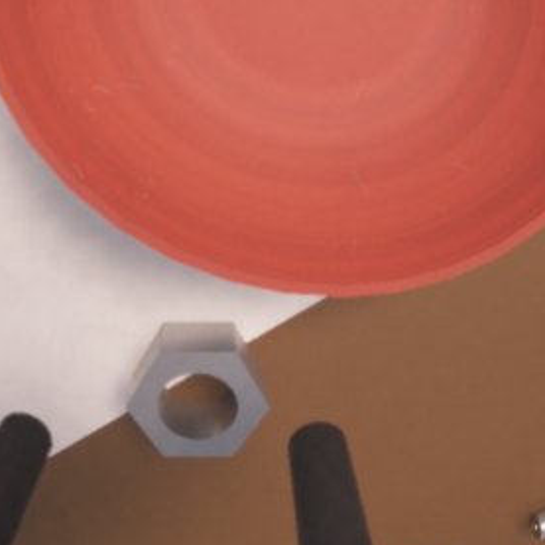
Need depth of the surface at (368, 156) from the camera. 148 millimeters from the camera.
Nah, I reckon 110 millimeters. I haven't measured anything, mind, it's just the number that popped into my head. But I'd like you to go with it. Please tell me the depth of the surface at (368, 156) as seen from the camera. It's about 148 millimeters away.
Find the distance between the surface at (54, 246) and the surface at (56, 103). The distance is about 56 millimeters.
